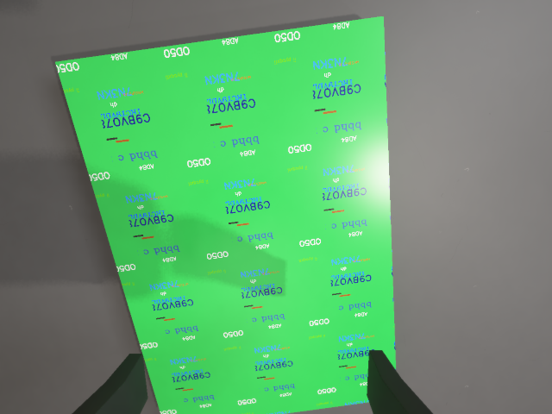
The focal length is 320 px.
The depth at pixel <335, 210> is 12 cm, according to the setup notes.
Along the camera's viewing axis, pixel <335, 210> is 12 cm out.
